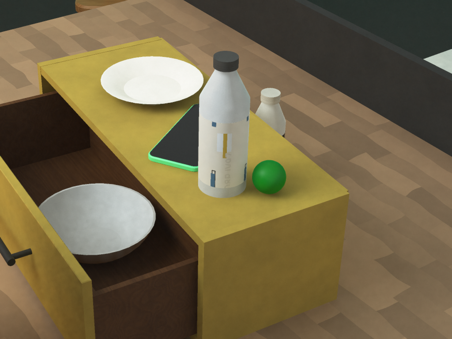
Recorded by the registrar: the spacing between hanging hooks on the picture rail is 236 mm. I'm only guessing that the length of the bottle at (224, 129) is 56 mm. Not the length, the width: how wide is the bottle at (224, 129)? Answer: Around 60 mm
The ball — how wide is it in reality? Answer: Around 41 mm
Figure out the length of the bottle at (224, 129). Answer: Around 187 mm
